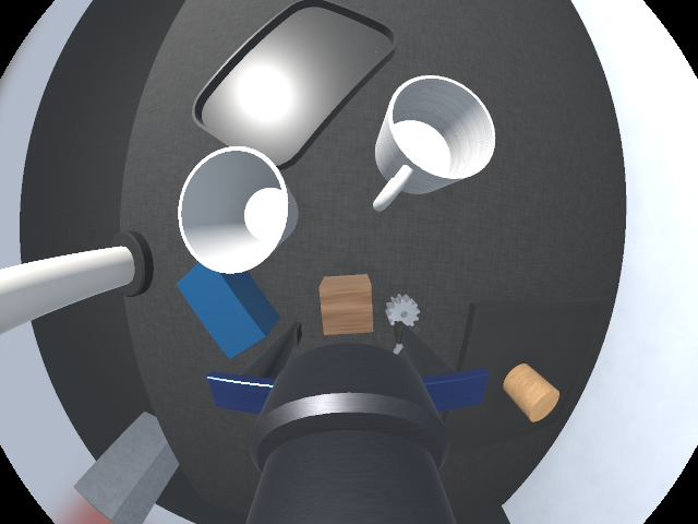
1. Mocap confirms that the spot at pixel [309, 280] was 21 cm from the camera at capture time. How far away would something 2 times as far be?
42 cm
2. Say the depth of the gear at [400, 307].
approx. 19.7 cm
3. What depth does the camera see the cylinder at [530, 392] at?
approx. 18 cm
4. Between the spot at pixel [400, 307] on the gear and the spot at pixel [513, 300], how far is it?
approx. 13 cm
